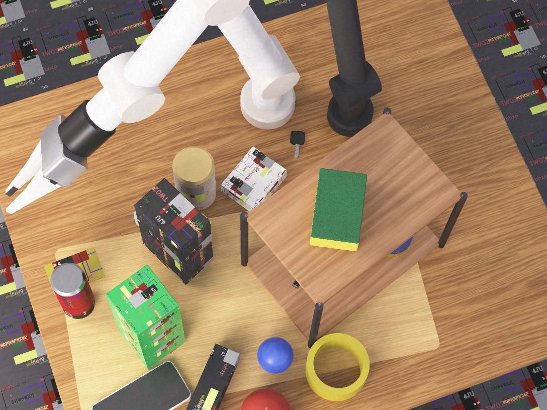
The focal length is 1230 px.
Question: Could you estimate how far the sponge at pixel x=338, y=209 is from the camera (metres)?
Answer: 1.74 m

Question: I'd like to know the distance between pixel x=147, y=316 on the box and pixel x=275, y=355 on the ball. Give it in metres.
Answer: 0.24 m

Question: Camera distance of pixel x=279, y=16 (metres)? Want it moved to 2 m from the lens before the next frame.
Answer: 2.98 m

